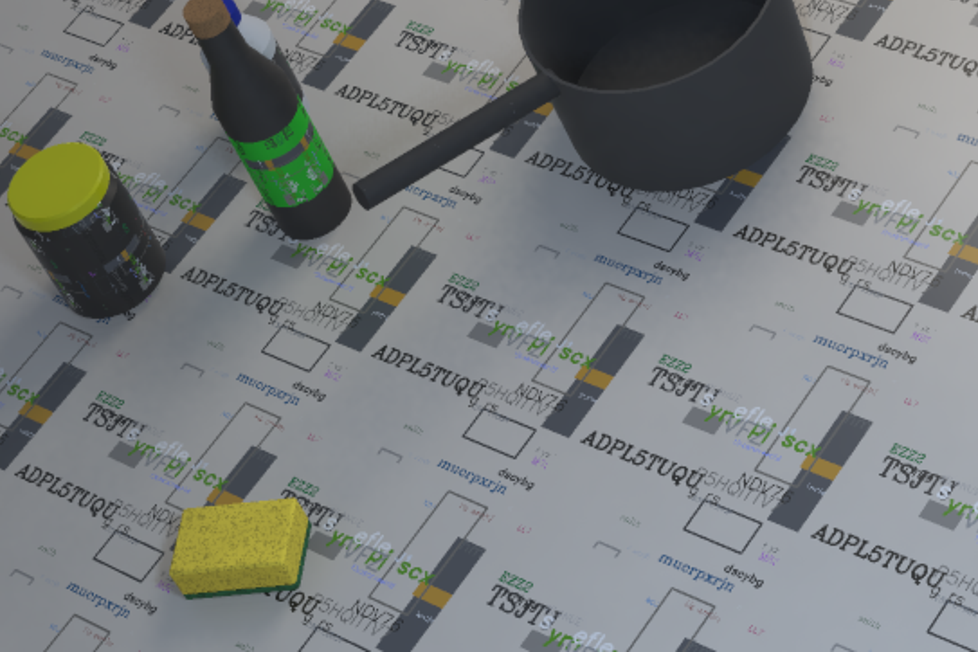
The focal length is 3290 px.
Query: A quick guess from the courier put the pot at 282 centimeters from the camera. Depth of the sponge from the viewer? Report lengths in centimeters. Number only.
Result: 227
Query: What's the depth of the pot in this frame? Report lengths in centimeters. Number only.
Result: 256
